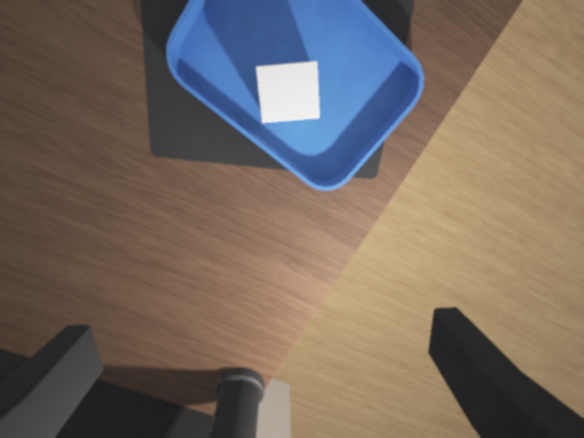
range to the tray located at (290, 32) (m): 0.355
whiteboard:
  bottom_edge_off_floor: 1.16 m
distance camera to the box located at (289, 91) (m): 0.319
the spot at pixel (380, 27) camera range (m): 0.329
